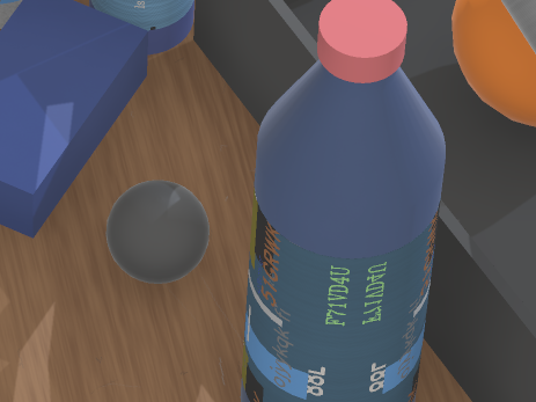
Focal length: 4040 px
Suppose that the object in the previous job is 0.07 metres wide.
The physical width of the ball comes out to 0.04 metres.
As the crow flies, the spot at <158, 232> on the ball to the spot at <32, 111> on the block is 0.08 metres.
